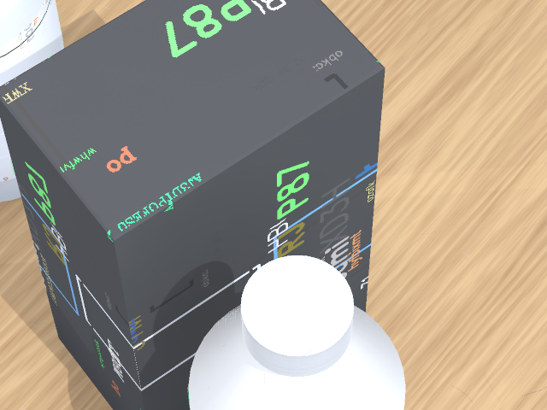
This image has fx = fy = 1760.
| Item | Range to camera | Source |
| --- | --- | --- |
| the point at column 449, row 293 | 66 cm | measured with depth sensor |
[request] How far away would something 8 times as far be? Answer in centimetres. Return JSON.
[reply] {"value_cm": 528}
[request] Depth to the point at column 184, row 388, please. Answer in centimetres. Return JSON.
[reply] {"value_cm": 59.2}
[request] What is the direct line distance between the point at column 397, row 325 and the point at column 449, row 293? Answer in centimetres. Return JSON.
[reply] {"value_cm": 2.4}
